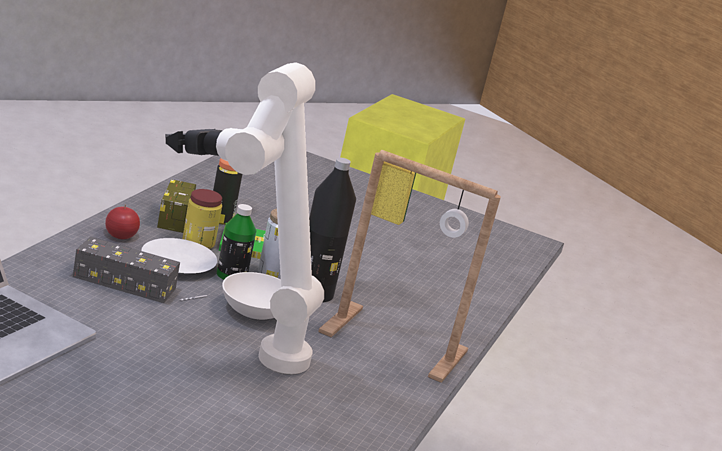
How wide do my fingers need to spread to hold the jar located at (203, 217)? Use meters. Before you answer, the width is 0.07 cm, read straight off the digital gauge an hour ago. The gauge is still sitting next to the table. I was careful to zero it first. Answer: Roughly 0.07 meters. The 0.07 cm figure must have the wrong number or unit.
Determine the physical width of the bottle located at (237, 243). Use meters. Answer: around 0.07 meters
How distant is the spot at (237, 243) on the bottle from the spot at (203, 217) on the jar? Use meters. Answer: around 0.14 meters
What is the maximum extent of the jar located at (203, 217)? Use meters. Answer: around 0.12 meters
